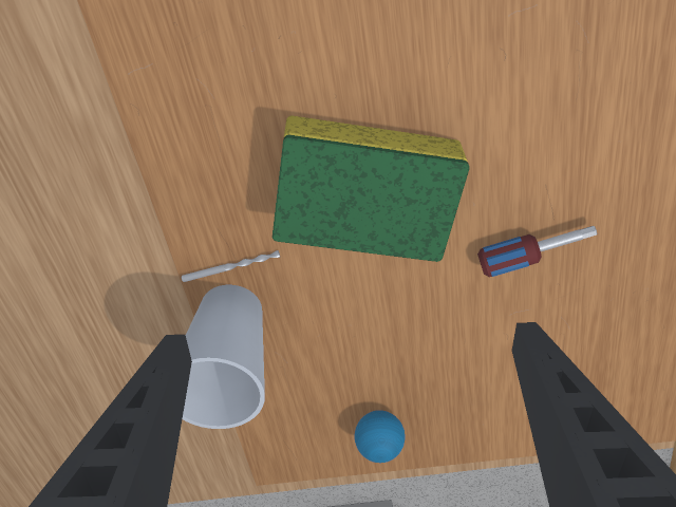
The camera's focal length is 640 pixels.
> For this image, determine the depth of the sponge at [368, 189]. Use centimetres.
39.4
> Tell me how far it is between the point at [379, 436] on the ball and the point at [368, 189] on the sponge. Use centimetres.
22.9
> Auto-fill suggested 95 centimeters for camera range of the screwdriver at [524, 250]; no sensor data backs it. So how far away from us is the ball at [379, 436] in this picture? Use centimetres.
52.4
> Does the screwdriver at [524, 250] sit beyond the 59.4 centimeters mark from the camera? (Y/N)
N.
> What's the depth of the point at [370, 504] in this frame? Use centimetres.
190.8
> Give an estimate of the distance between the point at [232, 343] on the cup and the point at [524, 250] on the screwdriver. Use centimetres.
20.6
